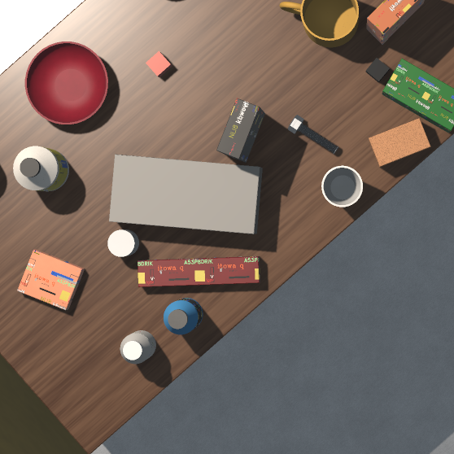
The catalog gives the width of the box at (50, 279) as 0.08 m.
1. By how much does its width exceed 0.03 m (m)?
0.05
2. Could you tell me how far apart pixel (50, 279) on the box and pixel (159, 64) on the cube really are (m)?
0.35
